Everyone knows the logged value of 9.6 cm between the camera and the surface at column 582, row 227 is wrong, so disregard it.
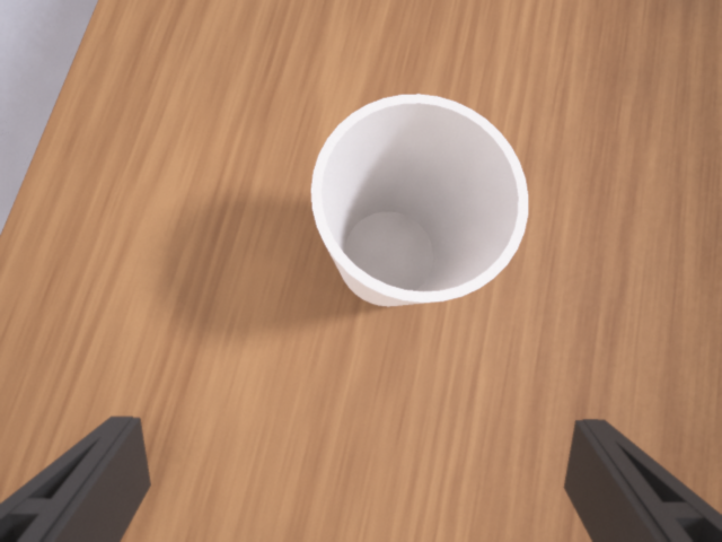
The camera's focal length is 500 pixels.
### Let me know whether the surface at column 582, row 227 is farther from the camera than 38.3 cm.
no

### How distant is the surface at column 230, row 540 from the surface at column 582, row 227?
roughly 21.3 cm

